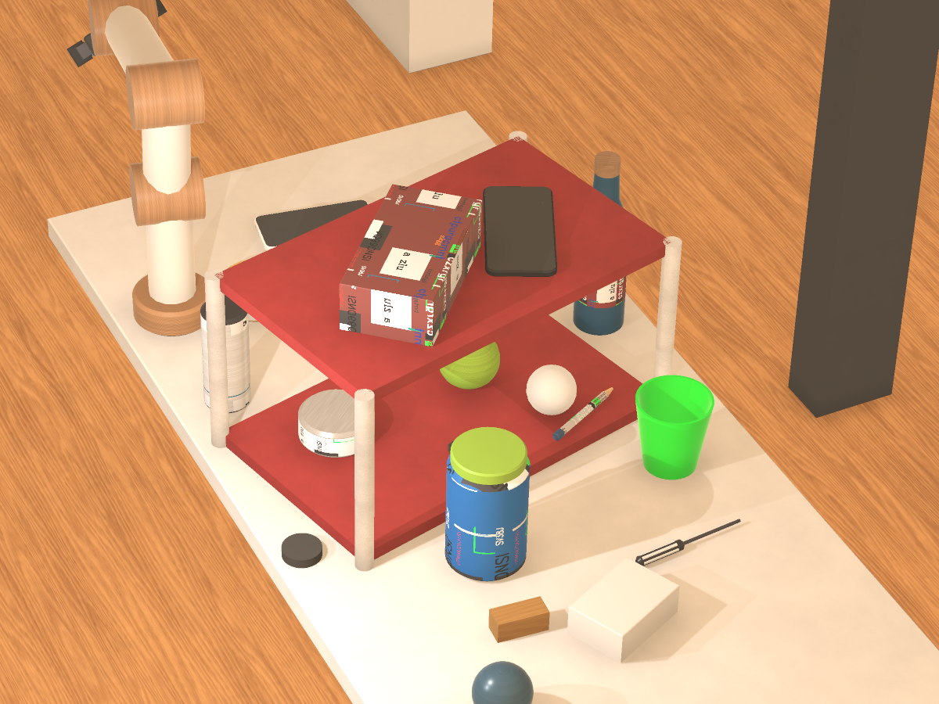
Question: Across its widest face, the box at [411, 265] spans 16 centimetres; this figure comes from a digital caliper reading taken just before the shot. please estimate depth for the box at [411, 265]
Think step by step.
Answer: Actual span ≈ 16.0 cm, as given
Endpoints: (362, 241), (459, 288)
Span in pixels = √((459 - 362)² + (288 - 241)²) = 108 px
Focal length ≈ 3050 px
Distance = focal length · actual span / span in pixels = 3050 · 16.0 / 108 = 451.9 cm
